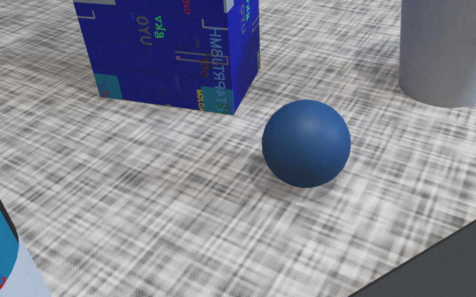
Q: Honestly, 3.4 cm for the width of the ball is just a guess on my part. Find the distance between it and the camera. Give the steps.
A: Physical size ≈ 4.1 cm
Opposite edges: (264, 157), (348, 129)
Size in the image = sqrt((348 - 264)^2 + (157 - 129)^2) = 89 px
Focal length ≈ 440 px
Distance from the camera = focal length * physical size / size in the image = 440 * 4.1 / 89 = 20.3 cm
